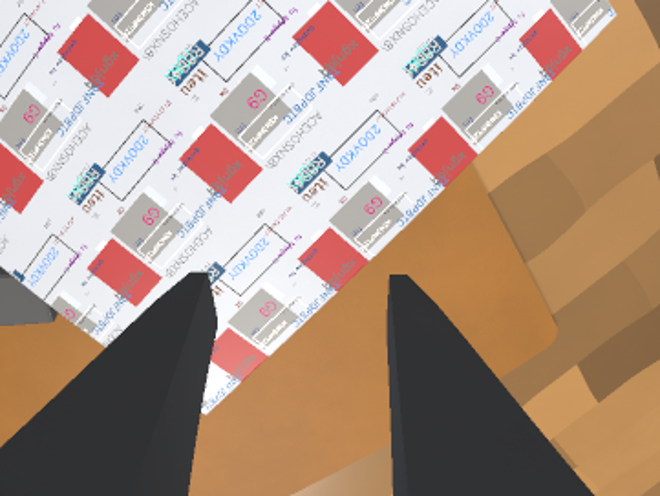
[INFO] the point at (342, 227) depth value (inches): 8
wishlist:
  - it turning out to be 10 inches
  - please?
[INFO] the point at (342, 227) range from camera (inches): 8
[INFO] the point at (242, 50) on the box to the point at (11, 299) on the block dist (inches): 6
